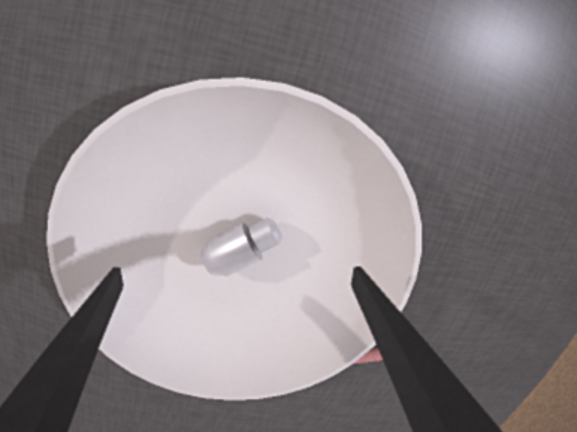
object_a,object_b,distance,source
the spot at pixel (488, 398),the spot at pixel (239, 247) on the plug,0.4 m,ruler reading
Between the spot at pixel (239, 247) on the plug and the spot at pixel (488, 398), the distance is 0.4 m.
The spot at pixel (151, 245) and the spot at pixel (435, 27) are 0.226 m apart.
